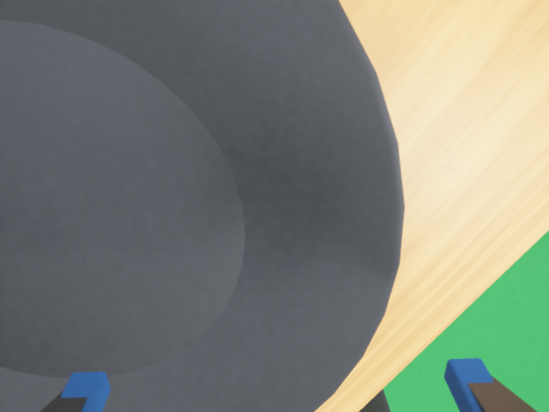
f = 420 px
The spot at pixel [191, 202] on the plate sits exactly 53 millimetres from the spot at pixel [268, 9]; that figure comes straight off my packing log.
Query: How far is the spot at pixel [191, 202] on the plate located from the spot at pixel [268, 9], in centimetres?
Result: 5.3
